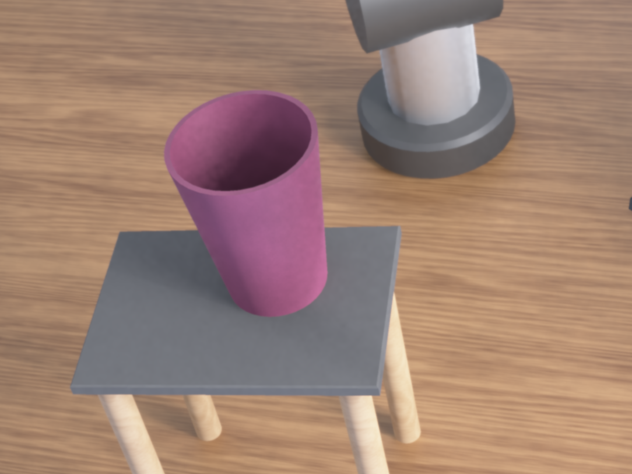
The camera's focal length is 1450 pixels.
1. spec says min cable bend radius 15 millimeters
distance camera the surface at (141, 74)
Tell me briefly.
Close to 1219 millimeters.
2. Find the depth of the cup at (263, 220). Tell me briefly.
Looks like 699 millimeters.
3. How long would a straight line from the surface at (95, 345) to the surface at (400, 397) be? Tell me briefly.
Close to 203 millimeters.
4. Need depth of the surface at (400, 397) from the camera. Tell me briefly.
Roughly 874 millimeters.
